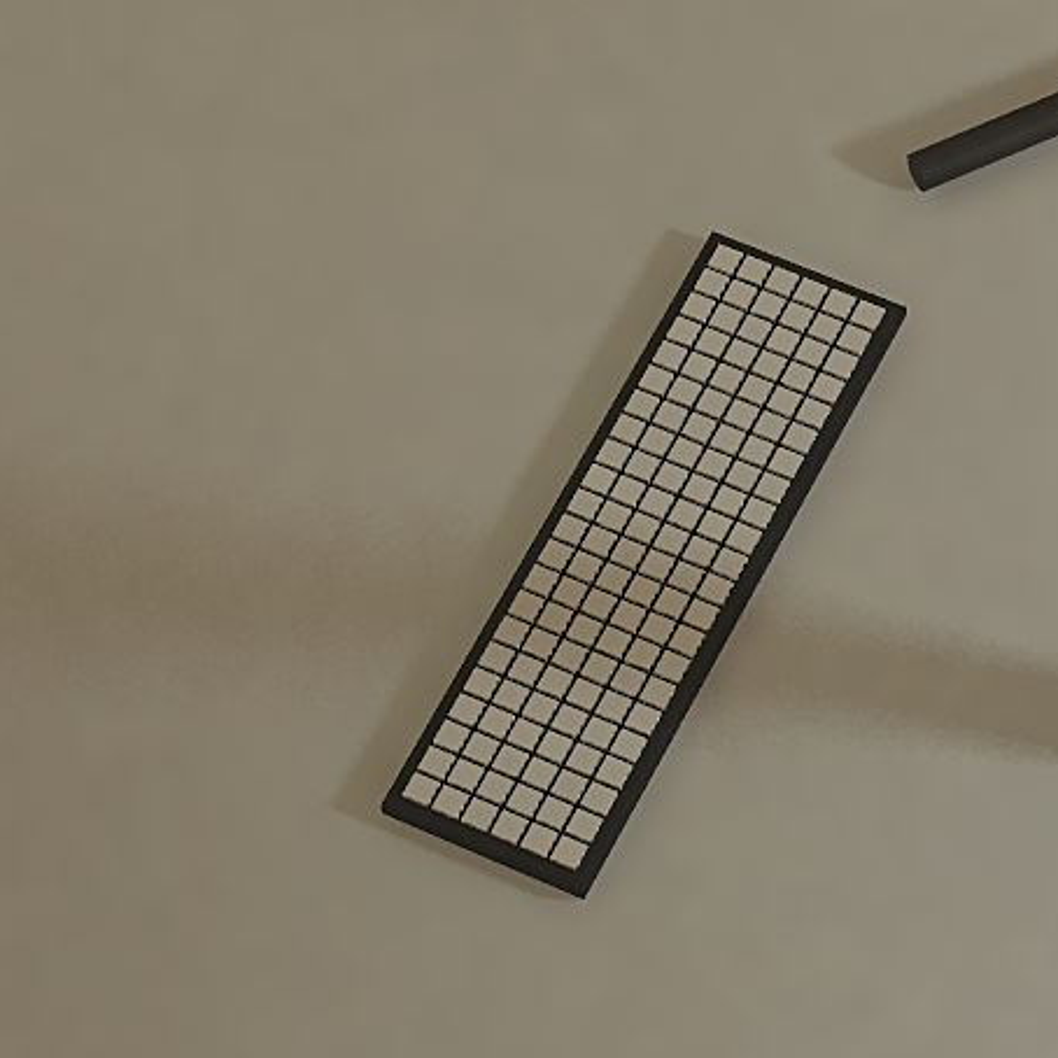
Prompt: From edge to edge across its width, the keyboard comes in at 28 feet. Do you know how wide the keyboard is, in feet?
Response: That 28 feet doesn't fit this picture. I'd estimate 0.4 feet.

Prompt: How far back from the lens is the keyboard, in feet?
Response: 9.9 feet

